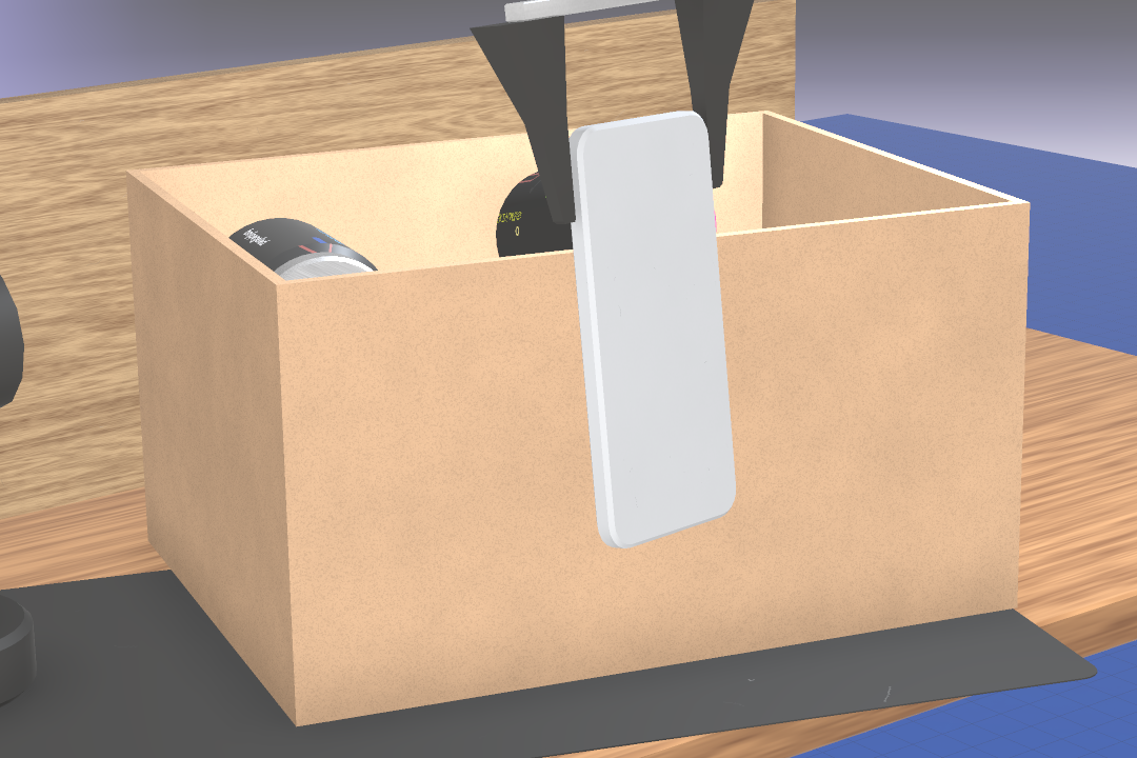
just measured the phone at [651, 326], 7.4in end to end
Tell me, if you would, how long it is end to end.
7.4in
